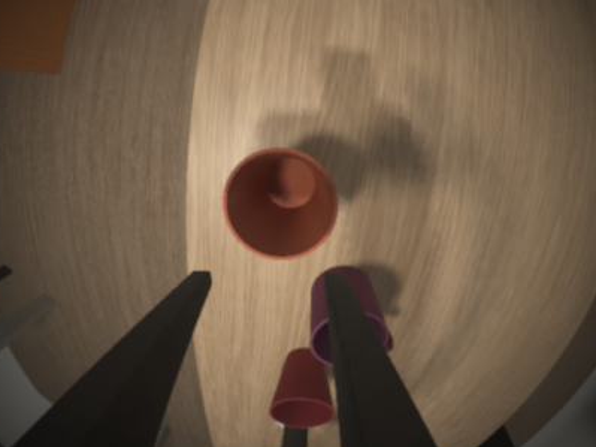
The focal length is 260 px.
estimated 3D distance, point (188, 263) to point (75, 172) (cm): 126.6
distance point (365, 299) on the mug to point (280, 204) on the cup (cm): 14.2
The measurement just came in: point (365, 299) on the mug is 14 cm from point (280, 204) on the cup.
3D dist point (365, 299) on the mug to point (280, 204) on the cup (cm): 14
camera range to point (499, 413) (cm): 47.3
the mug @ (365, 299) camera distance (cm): 25.5
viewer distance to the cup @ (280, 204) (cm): 29.6
